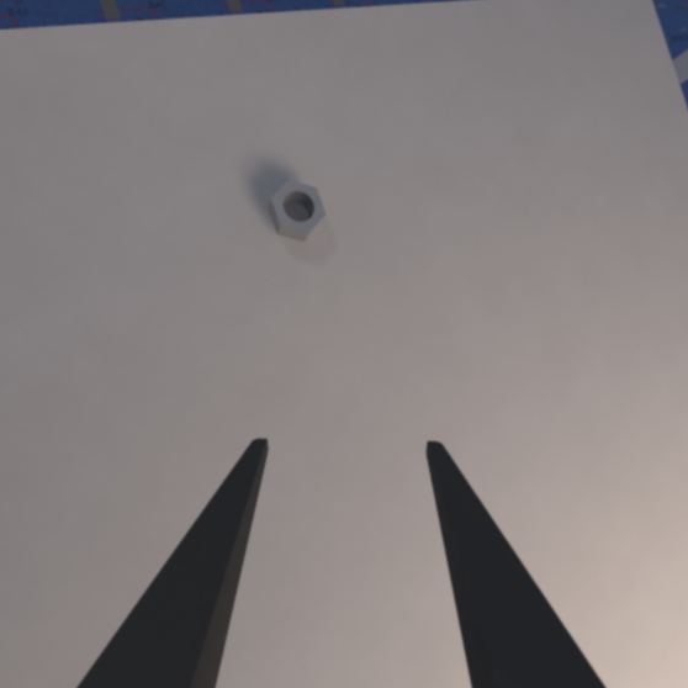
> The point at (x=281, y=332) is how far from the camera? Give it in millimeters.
319 mm.
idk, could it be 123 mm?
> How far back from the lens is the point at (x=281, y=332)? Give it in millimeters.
319 mm.
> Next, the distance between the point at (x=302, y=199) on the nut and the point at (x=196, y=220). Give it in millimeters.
85 mm.
